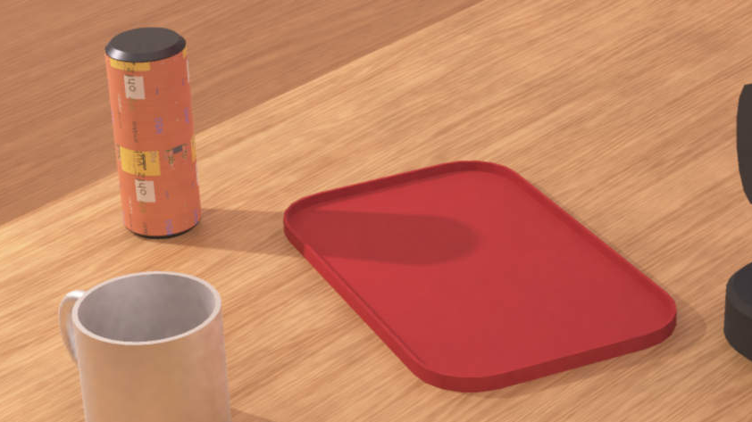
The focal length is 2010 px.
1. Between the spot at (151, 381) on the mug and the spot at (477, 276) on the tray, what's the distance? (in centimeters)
28.1
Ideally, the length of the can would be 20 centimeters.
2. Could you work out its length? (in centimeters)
14
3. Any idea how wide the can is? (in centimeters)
5.1
